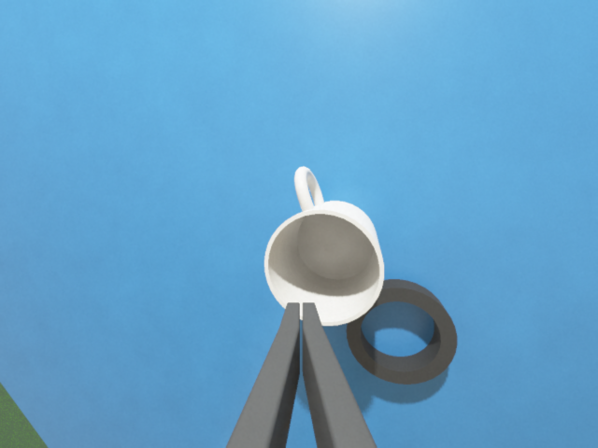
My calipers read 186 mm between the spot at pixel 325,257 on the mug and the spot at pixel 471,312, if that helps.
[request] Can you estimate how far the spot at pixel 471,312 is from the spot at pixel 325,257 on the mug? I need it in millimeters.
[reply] That's given as 186 mm.
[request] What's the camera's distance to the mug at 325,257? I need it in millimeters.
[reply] Depth: 337 mm.
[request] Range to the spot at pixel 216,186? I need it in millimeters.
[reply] It's 365 mm away.
